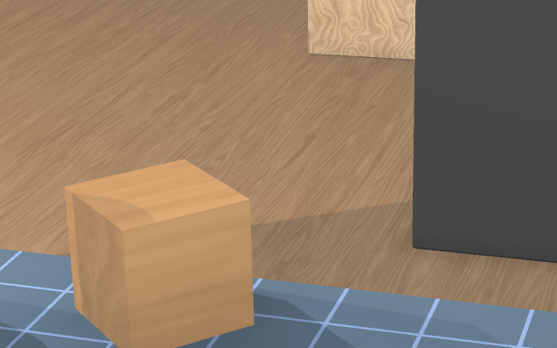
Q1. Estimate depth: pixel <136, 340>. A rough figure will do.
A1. 40 cm.

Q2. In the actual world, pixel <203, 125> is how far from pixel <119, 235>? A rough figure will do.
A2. 210 cm.

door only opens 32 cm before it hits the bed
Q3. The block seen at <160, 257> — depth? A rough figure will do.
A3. 39 cm.

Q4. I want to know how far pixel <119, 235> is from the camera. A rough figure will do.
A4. 39 cm.

